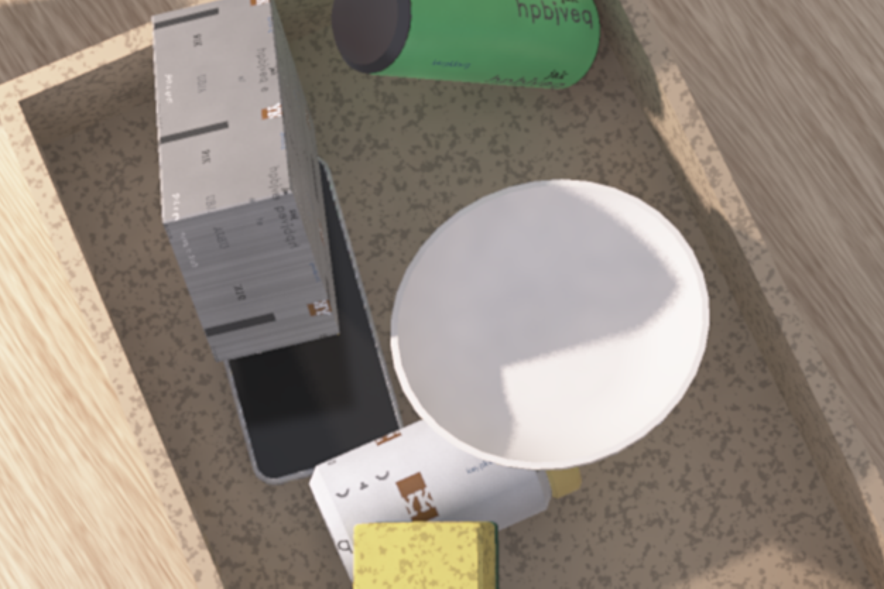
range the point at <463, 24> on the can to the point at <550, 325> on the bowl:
0.14 meters
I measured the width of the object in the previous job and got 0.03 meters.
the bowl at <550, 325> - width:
0.14 meters
